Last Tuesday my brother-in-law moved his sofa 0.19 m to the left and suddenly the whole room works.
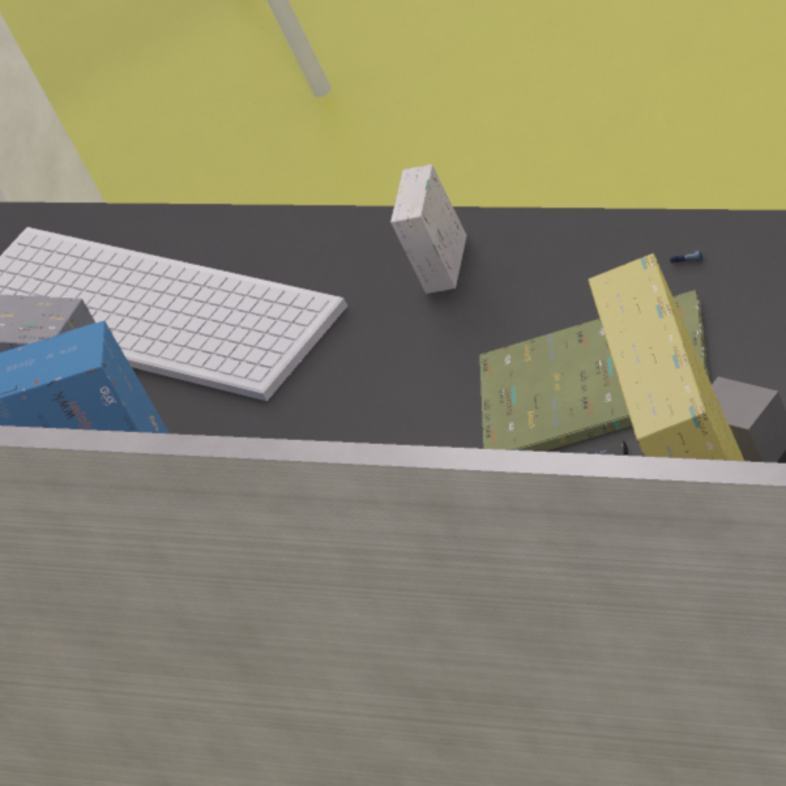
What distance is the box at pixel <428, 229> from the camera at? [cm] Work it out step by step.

Real size: about 11.4 cm
Edges: (402, 174), (455, 284)
Apparent size = sqrt((455 - 402)^2 + (284 - 174)^2) = 122 px
Focal length: about 3790 px
Distance = focal length * real size / apparent size = 3790 * 11.4 / 122 = 354.1 cm
